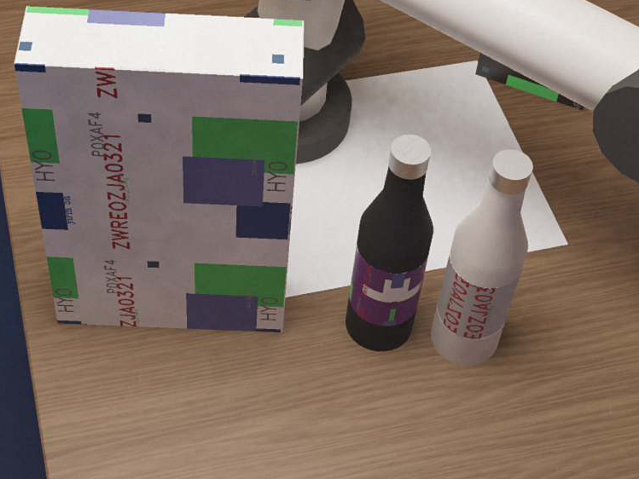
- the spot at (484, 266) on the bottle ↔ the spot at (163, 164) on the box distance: 10 inches
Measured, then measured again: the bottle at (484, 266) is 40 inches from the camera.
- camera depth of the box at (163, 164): 38 inches
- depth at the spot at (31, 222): 47 inches
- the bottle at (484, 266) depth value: 40 inches
